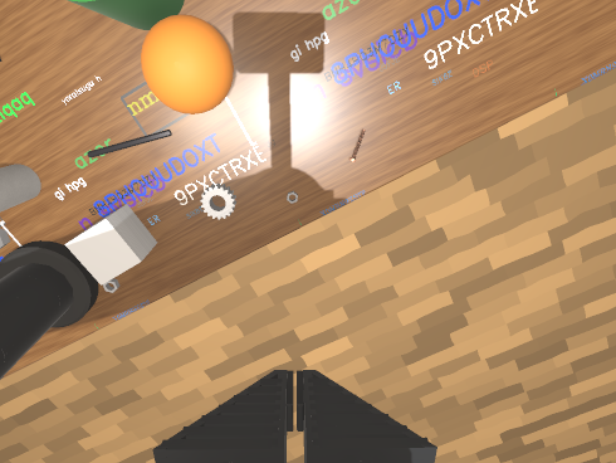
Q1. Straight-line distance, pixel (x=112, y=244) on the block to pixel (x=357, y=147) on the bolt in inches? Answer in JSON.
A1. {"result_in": 9.1}

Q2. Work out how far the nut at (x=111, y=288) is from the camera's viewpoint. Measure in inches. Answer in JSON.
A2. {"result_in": 15.2}

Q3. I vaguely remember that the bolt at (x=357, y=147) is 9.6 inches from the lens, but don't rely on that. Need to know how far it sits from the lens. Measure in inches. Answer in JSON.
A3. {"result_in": 13.8}

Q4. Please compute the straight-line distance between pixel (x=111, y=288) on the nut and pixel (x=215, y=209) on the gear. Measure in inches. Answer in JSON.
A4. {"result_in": 5.7}

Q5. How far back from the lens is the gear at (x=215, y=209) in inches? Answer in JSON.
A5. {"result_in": 14}

